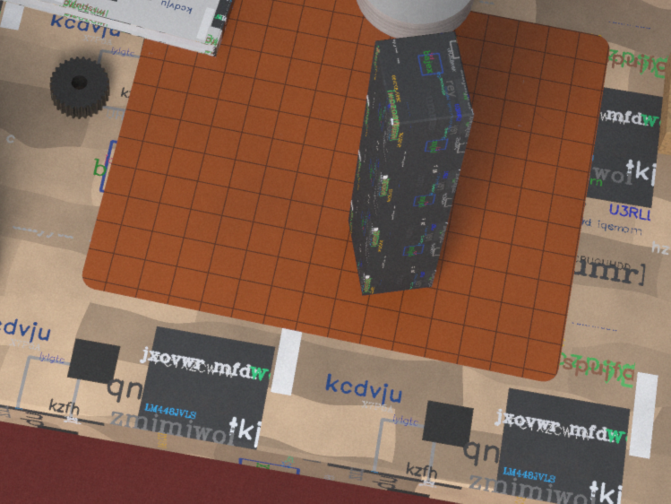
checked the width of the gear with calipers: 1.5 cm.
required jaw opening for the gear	1.5 cm
